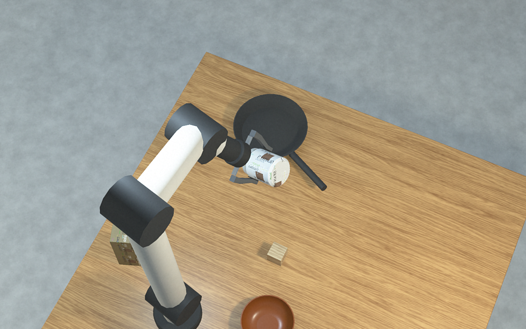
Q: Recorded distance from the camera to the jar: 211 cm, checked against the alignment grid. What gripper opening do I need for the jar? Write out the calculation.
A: Distance = 211.0 cm (your figure)
Opposite edges: (249, 159), (287, 176)
Apparent size = √((287 − 249)² + (176 − 159)²) = 42 px
Focal length ≈ 890 px
Real size = distance × apparent size / focal length = 211.0 × 42 / 890 = 10.0 cm
